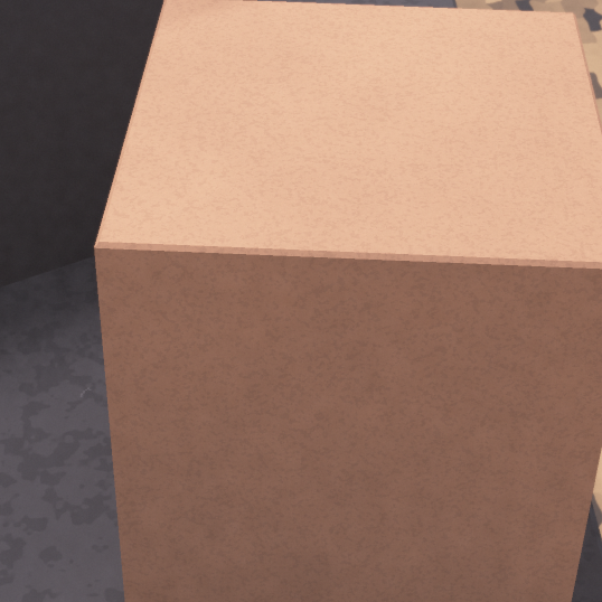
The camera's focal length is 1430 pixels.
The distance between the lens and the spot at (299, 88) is 28 cm.
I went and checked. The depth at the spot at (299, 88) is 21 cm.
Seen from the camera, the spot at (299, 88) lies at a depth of 21 cm.
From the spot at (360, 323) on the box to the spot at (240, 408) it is 2 cm.
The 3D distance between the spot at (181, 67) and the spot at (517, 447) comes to 8 cm.
